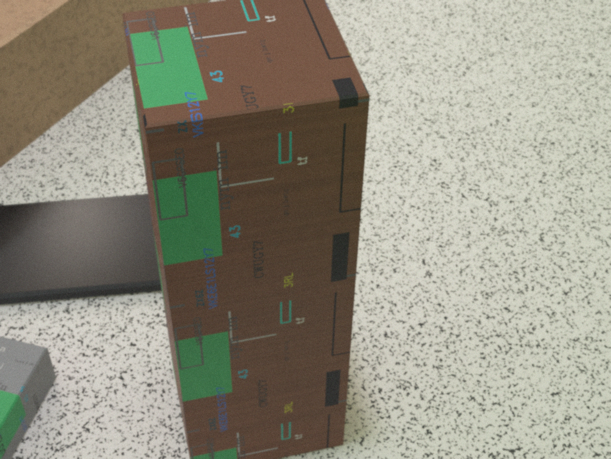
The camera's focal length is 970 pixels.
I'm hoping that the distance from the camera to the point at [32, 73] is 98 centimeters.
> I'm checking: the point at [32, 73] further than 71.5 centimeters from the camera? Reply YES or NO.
NO
